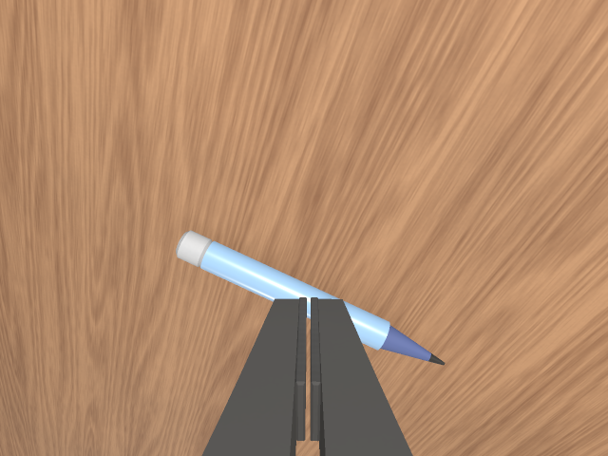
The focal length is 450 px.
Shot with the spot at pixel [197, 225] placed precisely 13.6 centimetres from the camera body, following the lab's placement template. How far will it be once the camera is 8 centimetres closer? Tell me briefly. It works out to 5.6 centimetres.
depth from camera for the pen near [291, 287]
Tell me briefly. Depth: 13.1 centimetres.
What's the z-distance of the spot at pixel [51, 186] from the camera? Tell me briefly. 14.3 centimetres from the camera.
